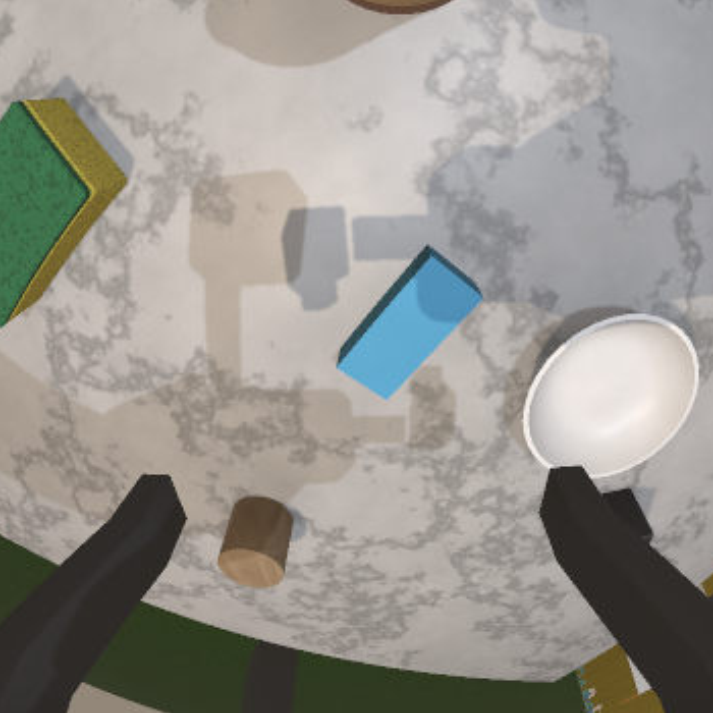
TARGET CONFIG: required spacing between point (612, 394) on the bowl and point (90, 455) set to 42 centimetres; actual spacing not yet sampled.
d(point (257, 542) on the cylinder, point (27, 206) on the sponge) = 22 centimetres.
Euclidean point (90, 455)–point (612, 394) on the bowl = 35 centimetres.
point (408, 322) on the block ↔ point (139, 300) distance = 14 centimetres.
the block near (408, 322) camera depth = 20 centimetres.
